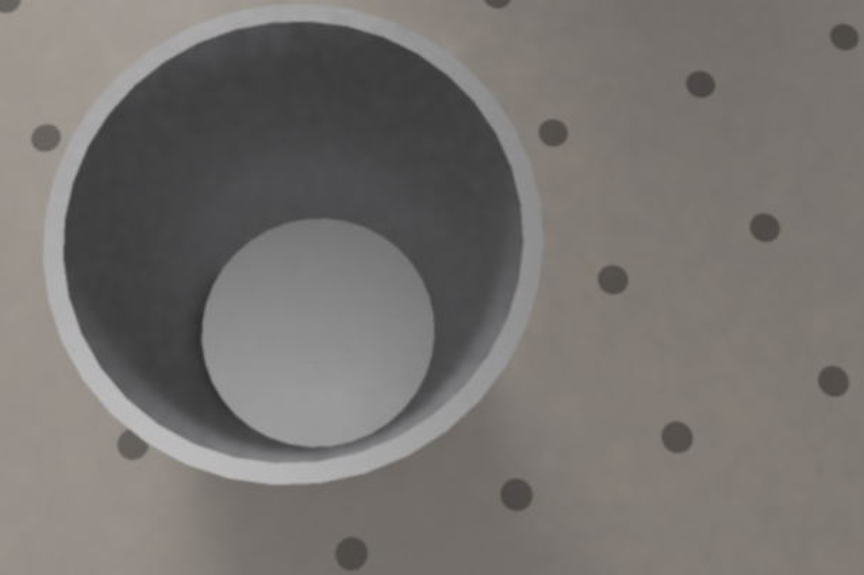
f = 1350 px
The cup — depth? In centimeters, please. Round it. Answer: About 28 cm from the camera.
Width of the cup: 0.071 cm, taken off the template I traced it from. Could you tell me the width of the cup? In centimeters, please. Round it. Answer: Roughly 8 cm. The 0.071 cm figure must have the wrong number or unit.
